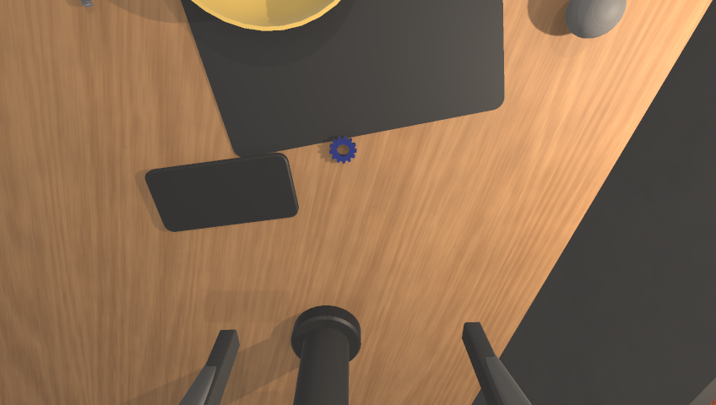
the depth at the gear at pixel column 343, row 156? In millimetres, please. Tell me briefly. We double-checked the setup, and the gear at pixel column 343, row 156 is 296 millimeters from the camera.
Depth: 296 millimeters.
